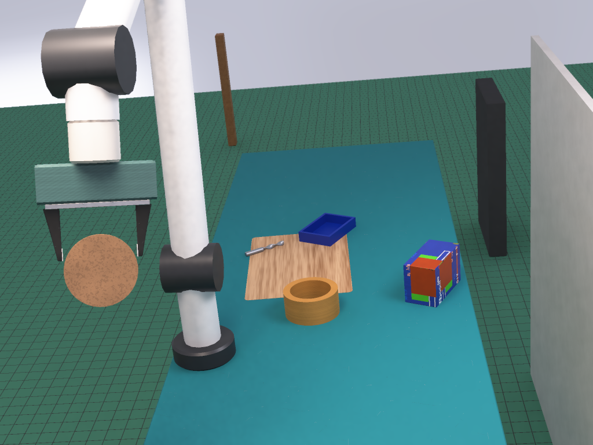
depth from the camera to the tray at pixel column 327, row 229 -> 212.9 cm
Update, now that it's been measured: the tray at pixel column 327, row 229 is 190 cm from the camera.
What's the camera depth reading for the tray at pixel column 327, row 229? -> 190 cm
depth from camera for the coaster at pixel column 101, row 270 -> 105 cm
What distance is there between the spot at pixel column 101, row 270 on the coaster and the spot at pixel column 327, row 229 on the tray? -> 89.4 cm
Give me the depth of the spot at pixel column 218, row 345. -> 145.5 cm
